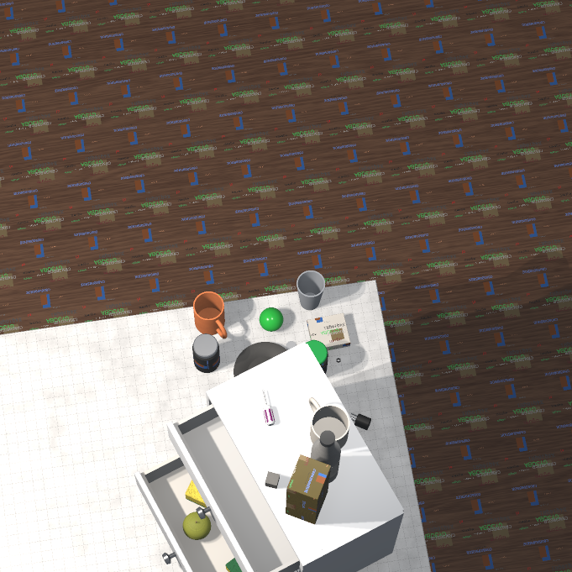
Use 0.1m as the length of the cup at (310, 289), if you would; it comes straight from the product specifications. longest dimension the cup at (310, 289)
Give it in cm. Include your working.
Real size = 10.0 cm (from the question)
No estimate is needed, so the answer is 10.0 cm.
